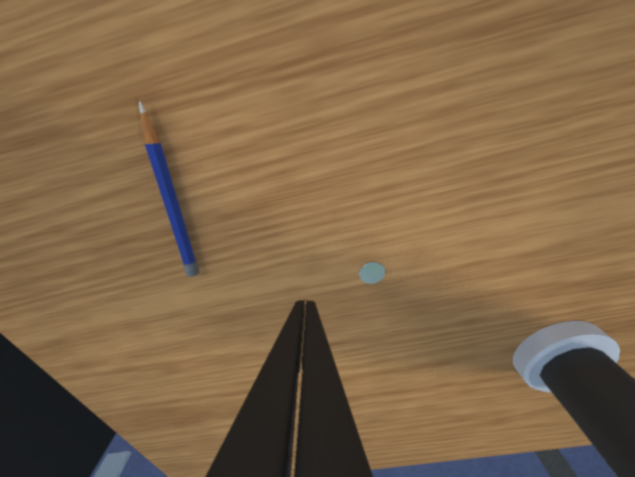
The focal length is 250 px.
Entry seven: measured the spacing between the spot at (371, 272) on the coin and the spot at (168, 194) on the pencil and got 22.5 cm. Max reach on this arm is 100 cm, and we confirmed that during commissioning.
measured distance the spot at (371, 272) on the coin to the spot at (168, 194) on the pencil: 22.5 cm.
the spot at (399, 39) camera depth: 19.5 cm.
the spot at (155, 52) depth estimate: 19.8 cm.
